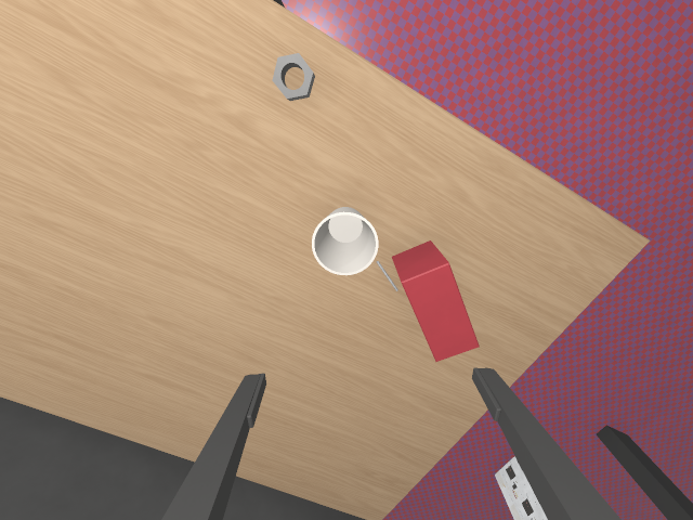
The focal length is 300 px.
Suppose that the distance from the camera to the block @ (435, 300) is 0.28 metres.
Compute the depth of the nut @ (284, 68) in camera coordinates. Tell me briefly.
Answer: The camera is 0.259 metres from the nut @ (284, 68).
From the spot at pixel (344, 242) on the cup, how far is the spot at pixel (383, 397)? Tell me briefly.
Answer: It comes to 0.231 metres.
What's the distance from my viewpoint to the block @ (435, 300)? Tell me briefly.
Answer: 0.28 metres.
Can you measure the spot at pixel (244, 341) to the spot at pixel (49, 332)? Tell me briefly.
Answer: It comes to 0.243 metres.
